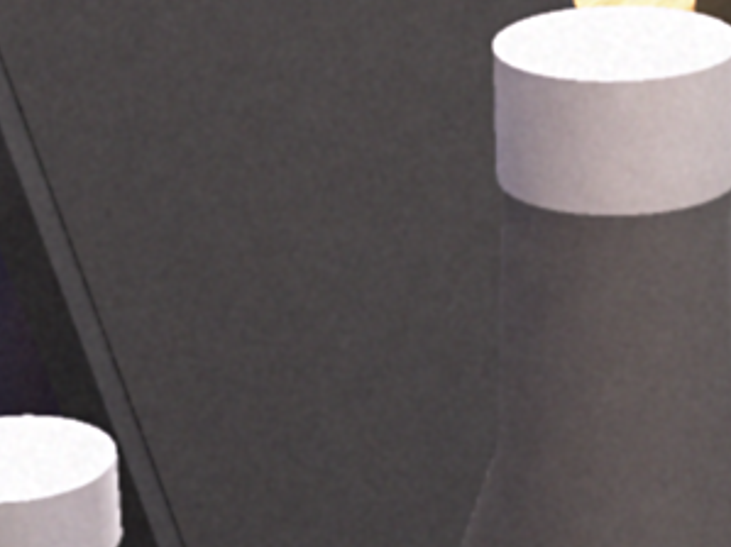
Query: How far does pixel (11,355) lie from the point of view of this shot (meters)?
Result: 0.755 metres.
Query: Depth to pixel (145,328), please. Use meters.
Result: 0.626 metres.
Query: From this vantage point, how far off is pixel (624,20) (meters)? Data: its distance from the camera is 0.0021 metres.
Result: About 0.45 metres, going by the photo. Is 0.0021 metres a typo?
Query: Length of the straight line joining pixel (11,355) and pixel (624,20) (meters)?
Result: 0.327 metres.
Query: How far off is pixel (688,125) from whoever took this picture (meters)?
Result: 0.432 metres.
